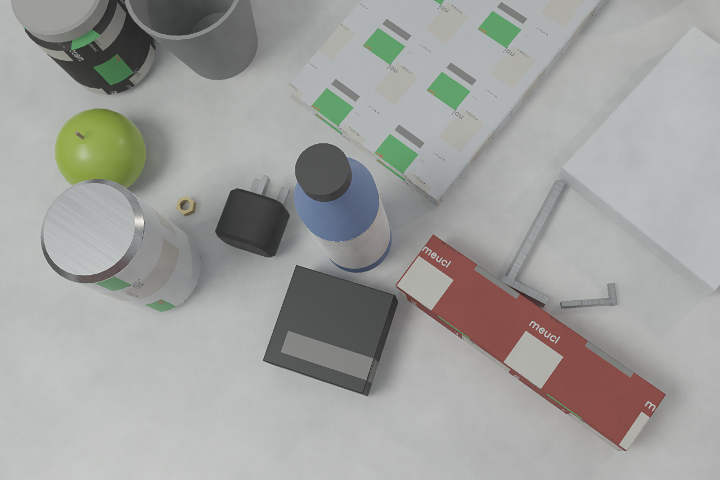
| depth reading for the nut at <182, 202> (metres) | 0.62 |
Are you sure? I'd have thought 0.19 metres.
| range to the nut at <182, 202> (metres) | 0.62 |
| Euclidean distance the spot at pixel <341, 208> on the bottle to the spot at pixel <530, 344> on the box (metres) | 0.16 |
